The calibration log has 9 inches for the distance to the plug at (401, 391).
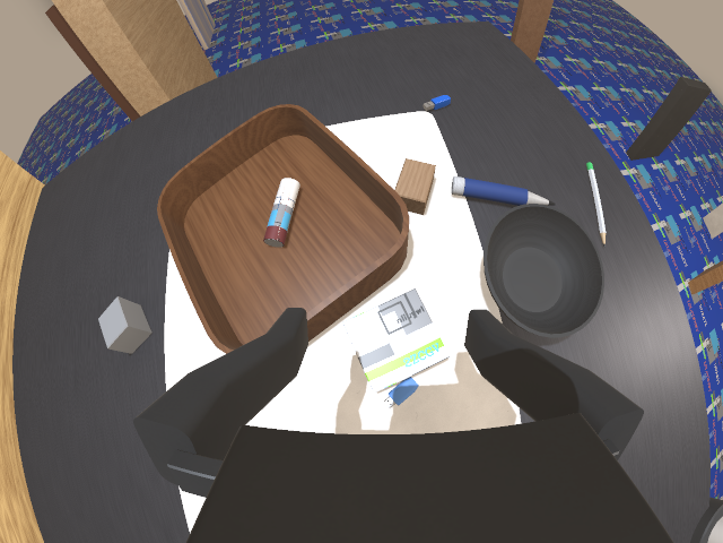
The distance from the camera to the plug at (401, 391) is 9 inches.
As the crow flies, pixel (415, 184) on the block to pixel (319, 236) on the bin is 4 inches.
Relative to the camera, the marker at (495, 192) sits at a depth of 11 inches.
